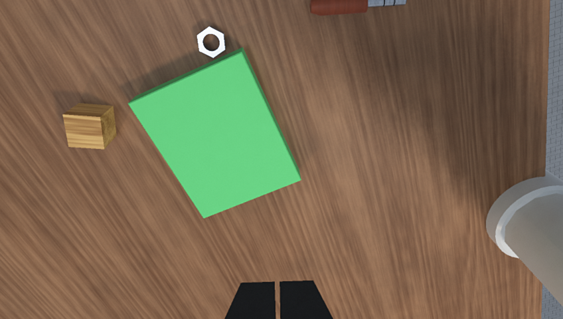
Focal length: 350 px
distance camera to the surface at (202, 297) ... 39.8 centimetres
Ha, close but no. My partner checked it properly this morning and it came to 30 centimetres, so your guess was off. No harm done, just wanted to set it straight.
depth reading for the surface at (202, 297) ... 30 centimetres
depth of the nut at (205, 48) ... 20.2 centimetres
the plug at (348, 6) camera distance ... 19.3 centimetres
